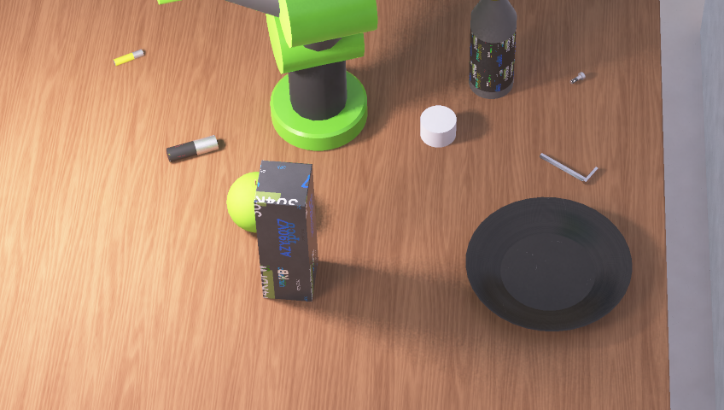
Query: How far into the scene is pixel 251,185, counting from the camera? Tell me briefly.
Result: That's 9.2 ft.
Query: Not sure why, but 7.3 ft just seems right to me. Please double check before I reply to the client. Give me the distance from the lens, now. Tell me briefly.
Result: Roughly 9.2 ft from the viewpoint.
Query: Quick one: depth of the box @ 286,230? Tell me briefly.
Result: About 8.8 ft.
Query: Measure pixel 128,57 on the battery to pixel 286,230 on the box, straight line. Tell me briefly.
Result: 1.7 ft or so.
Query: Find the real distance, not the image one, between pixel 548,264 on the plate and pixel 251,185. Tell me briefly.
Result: Around 1.3 ft.
